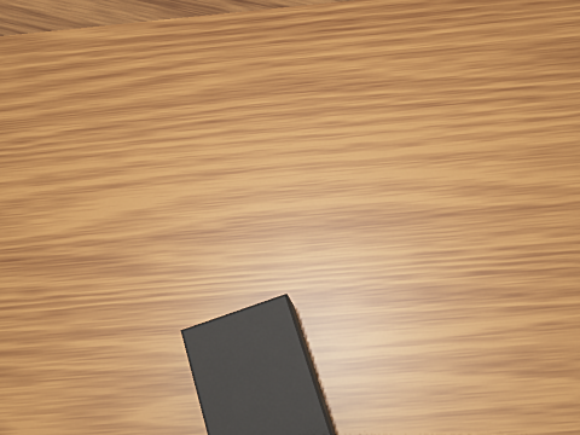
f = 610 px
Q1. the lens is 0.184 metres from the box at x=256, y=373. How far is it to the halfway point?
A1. 0.092 metres

